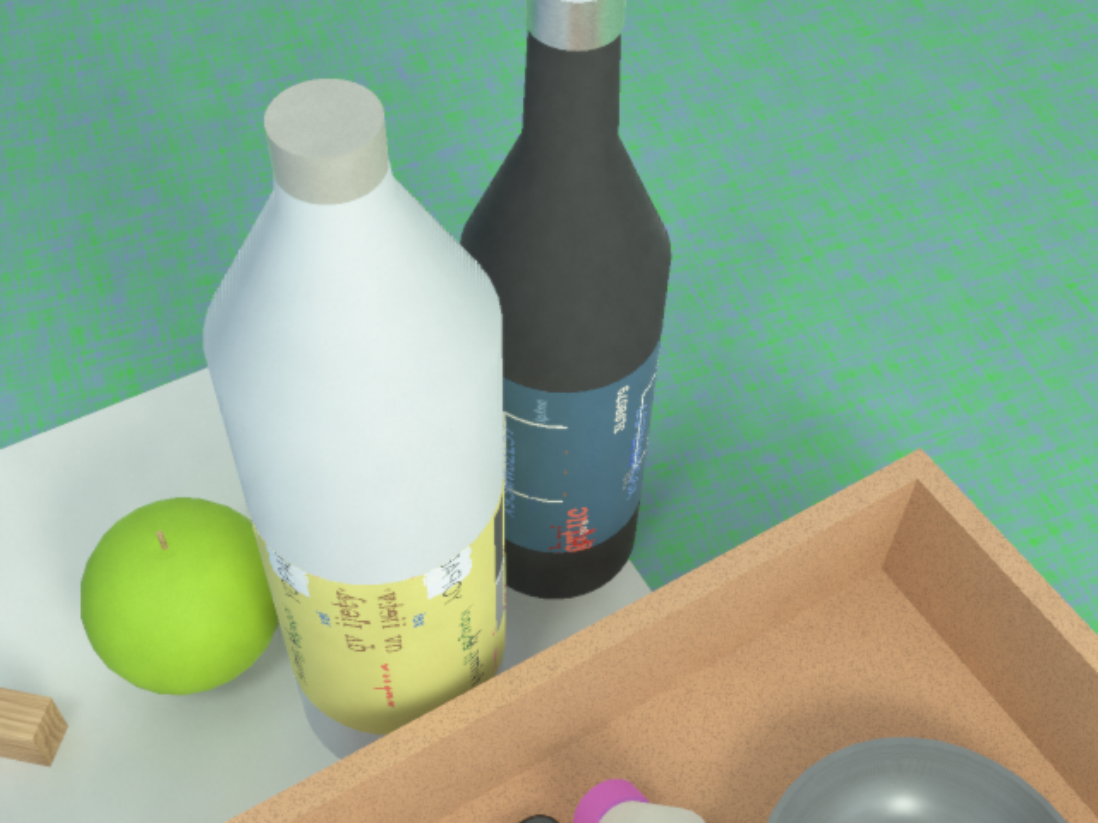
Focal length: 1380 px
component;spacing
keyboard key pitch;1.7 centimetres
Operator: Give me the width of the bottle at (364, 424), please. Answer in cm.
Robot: 8.4 centimetres
